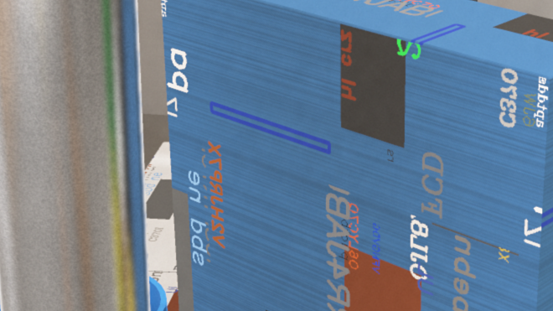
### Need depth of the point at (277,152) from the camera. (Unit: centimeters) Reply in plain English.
The point at (277,152) is at a depth of 56.6 cm.

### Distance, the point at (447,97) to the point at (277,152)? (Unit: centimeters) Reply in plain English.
Taking depth into account, the point at (447,97) and the point at (277,152) are 9.8 cm apart.

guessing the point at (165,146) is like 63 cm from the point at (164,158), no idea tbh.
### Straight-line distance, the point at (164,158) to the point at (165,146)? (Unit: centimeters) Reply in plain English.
The vector from the point at (164,158) to the point at (165,146) has a length of 2.5 cm.

